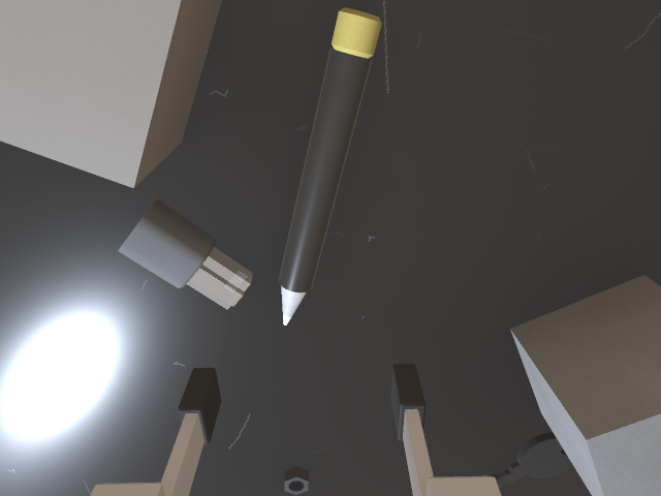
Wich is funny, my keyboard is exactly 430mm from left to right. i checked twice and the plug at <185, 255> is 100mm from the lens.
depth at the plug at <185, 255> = 100mm
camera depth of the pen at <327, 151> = 94mm
